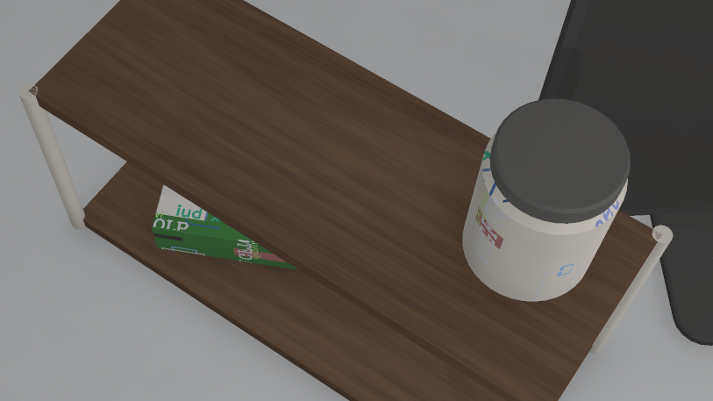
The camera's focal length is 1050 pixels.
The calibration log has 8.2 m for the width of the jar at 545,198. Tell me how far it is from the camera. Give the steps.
8.2 m can't be right, so I'll go by the picture.
Actual size ~ 8.2 cm
Edges: (479, 167), (607, 231)
Size in the image = sqrt((607 - 479)**2 + (231 - 167)**2) = 143 px
Depth = focal length * actual size / size in the image = 1050 * 8.2 / 143 = 60.2 cm
